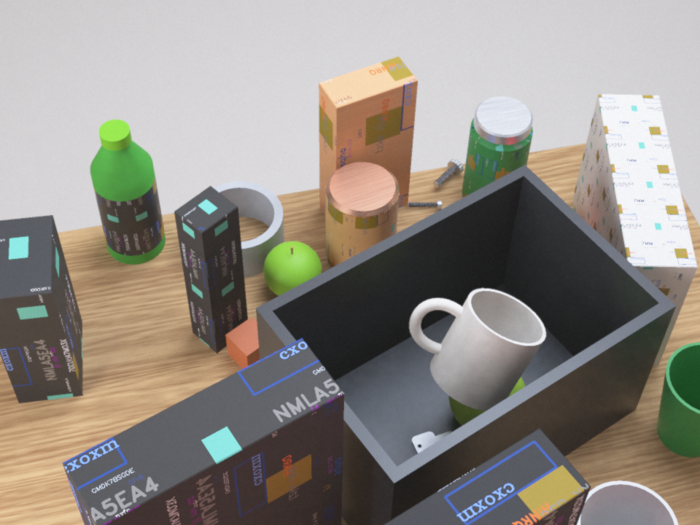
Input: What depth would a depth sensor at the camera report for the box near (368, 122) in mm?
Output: It's about 1165 mm away.
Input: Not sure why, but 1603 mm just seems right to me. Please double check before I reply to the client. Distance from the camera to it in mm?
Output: 1165 mm from the camera.
